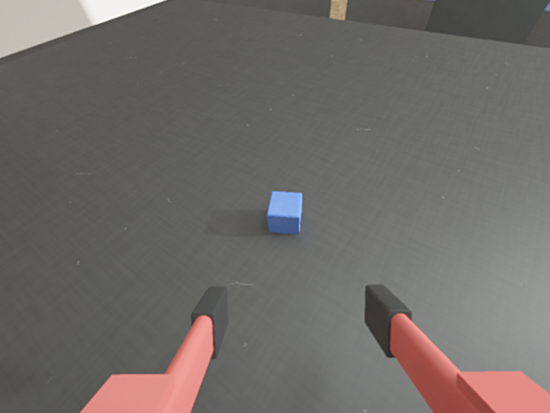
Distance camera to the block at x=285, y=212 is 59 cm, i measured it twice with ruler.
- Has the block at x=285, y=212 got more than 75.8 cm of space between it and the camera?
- Nope.
